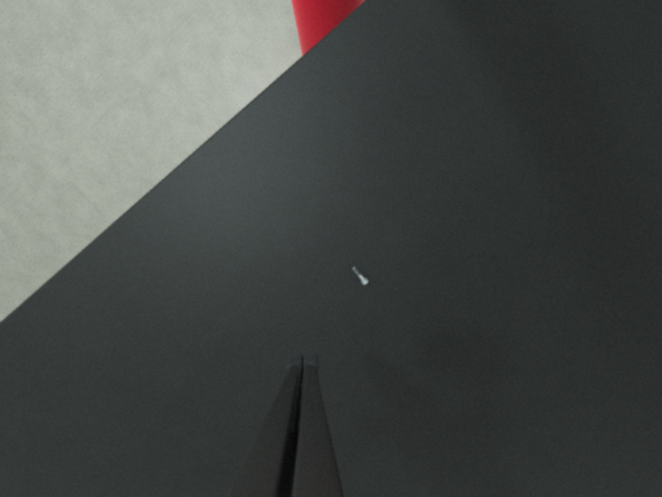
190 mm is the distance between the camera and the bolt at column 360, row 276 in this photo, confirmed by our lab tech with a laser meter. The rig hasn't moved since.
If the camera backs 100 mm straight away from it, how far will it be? It works out to 290 mm.
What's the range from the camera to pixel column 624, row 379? The camera is 228 mm from pixel column 624, row 379.
